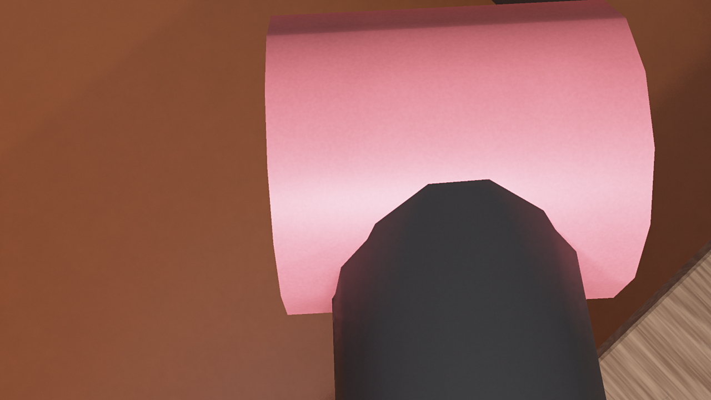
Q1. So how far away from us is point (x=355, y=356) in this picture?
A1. About 164 millimetres

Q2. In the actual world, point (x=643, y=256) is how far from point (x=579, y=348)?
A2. About 1359 millimetres

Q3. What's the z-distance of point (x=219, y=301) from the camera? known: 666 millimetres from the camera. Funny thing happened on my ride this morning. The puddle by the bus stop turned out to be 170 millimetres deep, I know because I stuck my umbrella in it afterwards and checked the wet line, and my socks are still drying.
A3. 666 millimetres

